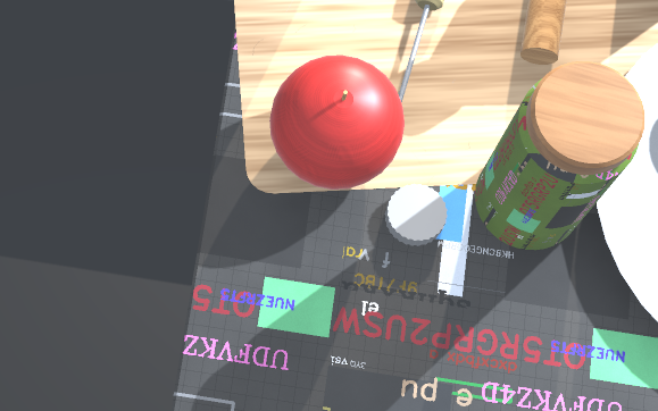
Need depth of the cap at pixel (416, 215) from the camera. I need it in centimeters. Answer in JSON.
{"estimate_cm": 96.4}
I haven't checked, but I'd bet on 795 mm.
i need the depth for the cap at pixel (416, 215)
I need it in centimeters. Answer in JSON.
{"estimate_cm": 96.4}
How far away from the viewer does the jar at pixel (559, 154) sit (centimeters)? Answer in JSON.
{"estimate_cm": 83.3}
